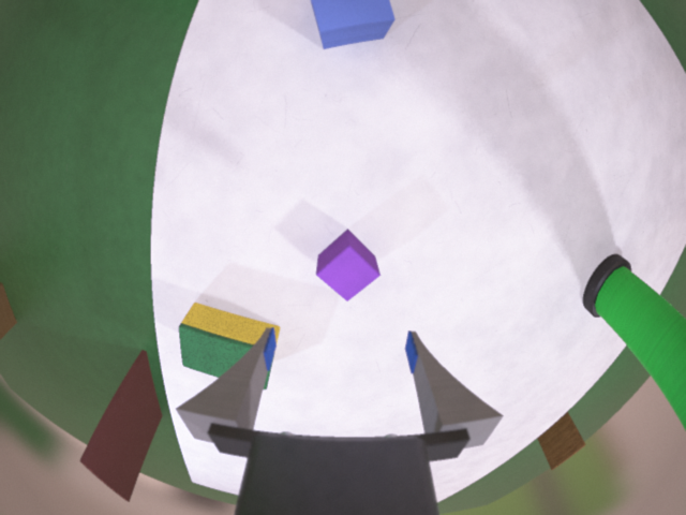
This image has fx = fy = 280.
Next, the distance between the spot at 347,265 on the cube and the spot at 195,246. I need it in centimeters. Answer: 14 cm
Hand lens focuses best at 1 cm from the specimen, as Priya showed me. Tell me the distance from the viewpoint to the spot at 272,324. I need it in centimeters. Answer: 27.1 cm
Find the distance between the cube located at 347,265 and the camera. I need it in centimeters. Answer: 20.6 cm
